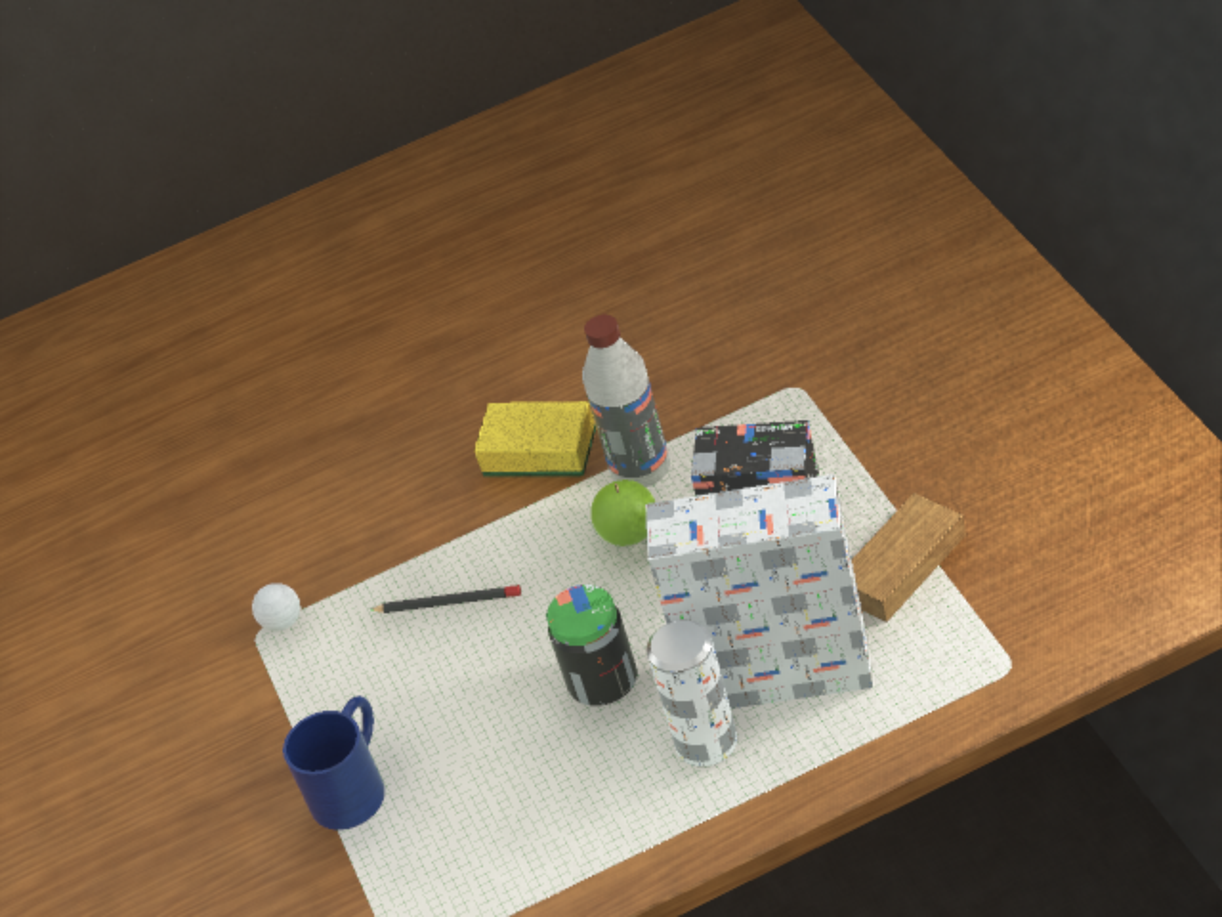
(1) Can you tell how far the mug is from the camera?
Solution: The mug sits 2.01 metres from the camera.
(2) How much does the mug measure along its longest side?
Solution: The overall length of the mug works out to 0.1 metres.
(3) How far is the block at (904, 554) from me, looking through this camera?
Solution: The z-distance from the camera to the block at (904, 554) is 2.11 metres.
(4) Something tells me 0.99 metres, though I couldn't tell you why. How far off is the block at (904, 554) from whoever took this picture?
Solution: The distance between the lens and the block at (904, 554) is 2.11 metres.
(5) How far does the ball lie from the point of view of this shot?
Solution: The depth at the ball is 2.21 metres.
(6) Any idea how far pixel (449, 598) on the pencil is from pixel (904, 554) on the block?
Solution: The vector from pixel (449, 598) on the pencil to pixel (904, 554) on the block has a length of 0.41 metres.
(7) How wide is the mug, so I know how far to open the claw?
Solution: The mug measures 0.07 metres across.
